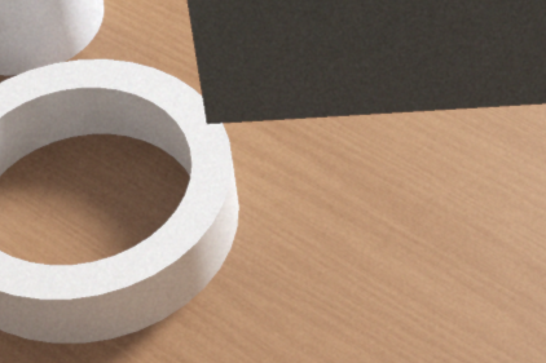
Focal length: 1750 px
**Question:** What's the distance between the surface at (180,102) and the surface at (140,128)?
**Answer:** roughly 0.025m

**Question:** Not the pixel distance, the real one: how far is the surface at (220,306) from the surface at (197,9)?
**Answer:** roughly 0.155m

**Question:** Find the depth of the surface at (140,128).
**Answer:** roughly 0.606m

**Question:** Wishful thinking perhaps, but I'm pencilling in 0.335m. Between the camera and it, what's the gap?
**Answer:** roughly 0.606m

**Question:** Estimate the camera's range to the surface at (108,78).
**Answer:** roughly 0.598m

